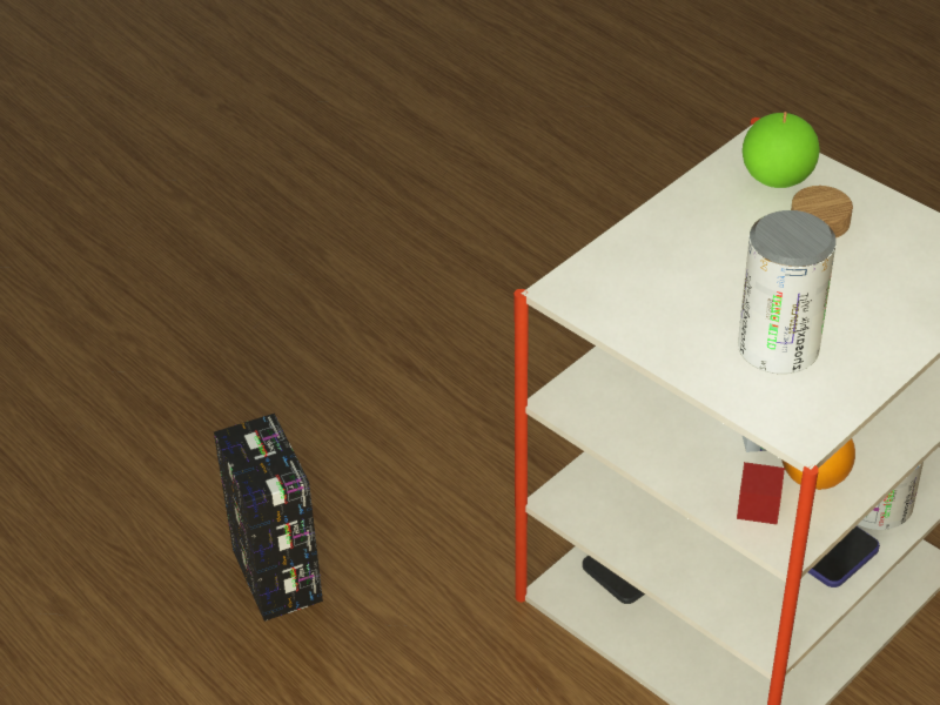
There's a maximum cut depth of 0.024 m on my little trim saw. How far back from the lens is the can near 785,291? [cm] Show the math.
Physical size ≈ 6.5 cm
Endpoints: (744, 286), (828, 297)
Apparent size = sqrt((828 - 744)^2 + (297 - 286)^2) = 85 px
Focal length ≈ 1870 px
Distance = focal length * physical size / apparent size = 1870 * 6.5 / 85 = 143.0 cm
